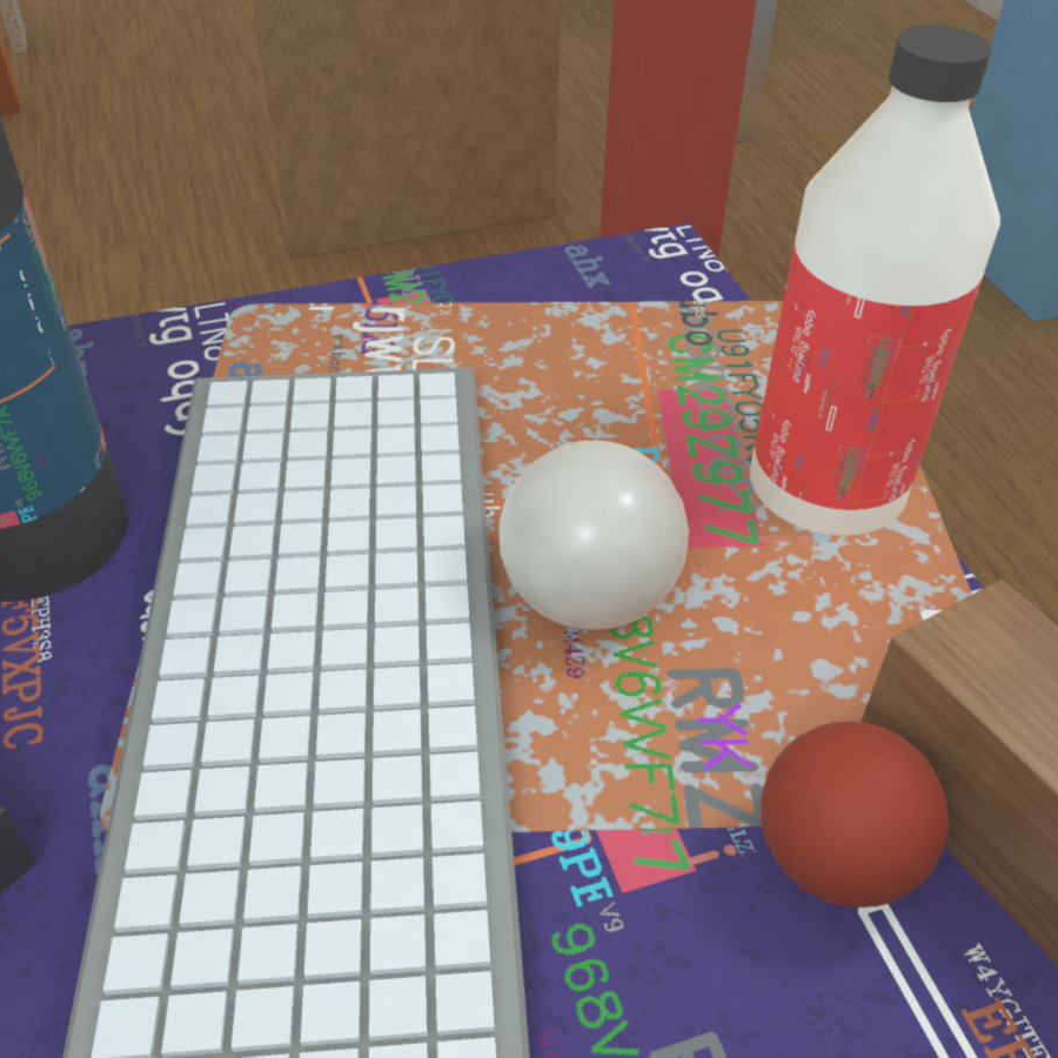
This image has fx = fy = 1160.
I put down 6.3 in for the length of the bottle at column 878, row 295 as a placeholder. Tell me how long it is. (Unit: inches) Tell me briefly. Probably 7.8 in.
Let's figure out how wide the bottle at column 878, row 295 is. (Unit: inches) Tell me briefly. 2.6 in
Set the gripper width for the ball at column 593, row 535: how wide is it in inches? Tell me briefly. 2.7 in
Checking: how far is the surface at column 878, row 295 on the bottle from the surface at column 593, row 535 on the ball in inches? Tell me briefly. Estimated: 5.2 in.
